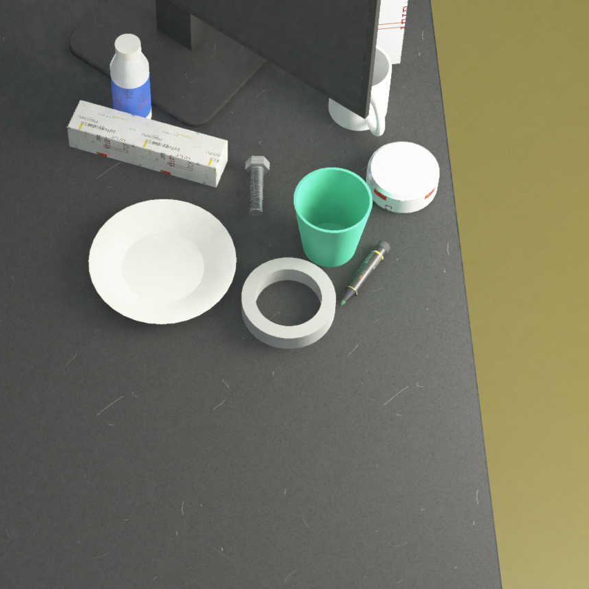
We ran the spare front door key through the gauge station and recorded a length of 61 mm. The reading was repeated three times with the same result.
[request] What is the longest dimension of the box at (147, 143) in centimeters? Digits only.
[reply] 19
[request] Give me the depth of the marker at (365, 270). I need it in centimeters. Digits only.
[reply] 218
